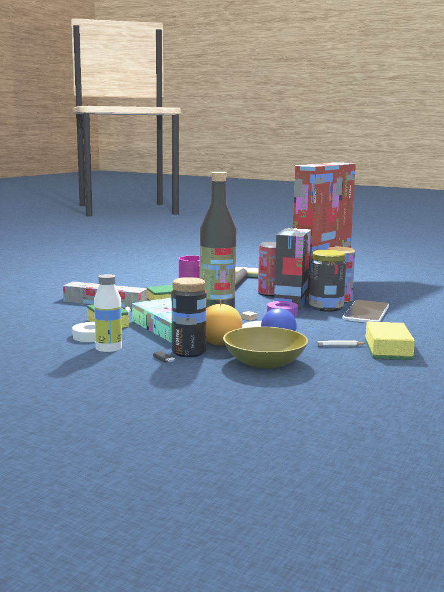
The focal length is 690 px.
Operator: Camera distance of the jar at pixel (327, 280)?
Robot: Somewhere near 150.6 cm.
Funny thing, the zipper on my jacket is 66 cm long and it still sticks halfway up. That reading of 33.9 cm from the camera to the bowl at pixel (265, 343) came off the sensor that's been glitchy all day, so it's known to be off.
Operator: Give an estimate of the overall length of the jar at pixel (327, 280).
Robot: Around 13.5 cm, longest side.
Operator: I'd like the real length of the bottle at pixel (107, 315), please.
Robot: I'd put the bottle at pixel (107, 315) at 13.8 cm.
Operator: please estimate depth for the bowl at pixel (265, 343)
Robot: The depth is 124.8 cm.
